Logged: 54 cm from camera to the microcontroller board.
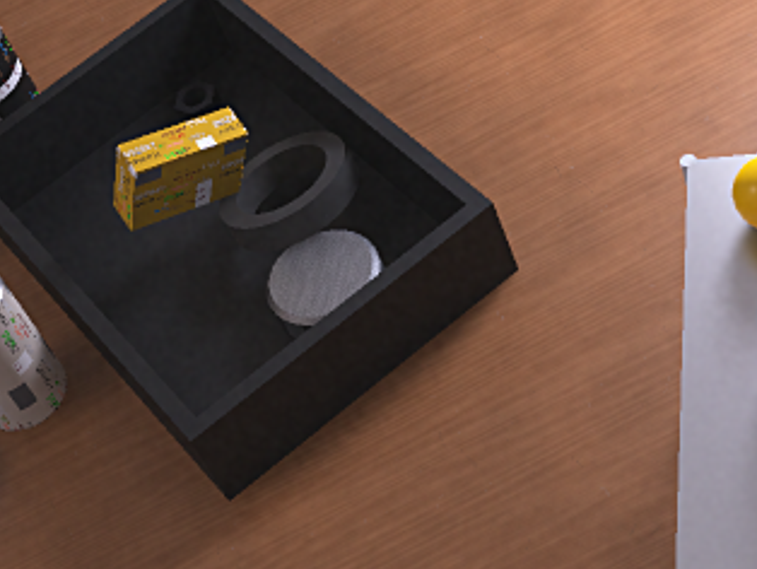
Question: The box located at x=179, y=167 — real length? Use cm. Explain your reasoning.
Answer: Distance ≈ 139.7 cm
Edges: (117, 190), (244, 144)
Size in the image = √((244 − 117)² + (190 − 144)²) = 135 px
Focal length ≈ 1940 px
Real size = distance × size in the image / focal length = 139.7 × 135 / 1940 = 9.7 cm
